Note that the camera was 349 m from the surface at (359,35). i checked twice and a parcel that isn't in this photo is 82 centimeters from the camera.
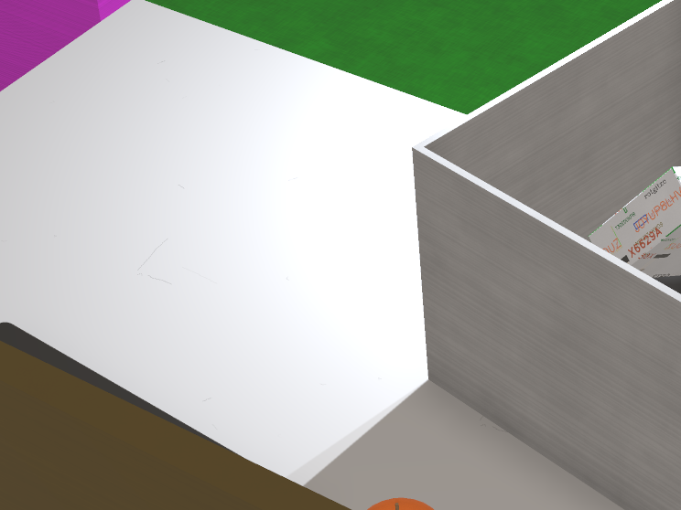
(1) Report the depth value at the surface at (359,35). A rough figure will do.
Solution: About 349 centimeters, going by the photo. Is 349 m a typo?
